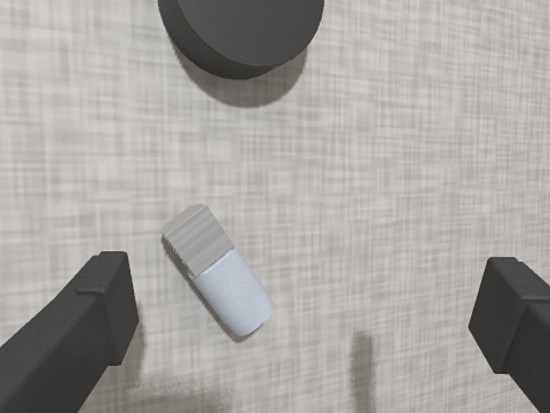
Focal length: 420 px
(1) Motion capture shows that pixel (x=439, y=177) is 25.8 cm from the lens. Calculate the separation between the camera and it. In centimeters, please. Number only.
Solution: 25.8
